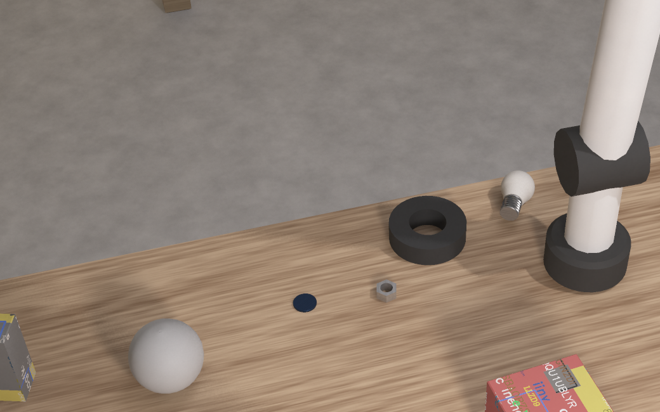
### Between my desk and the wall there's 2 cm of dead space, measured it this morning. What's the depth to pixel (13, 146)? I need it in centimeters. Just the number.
212

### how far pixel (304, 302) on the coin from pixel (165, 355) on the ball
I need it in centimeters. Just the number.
14

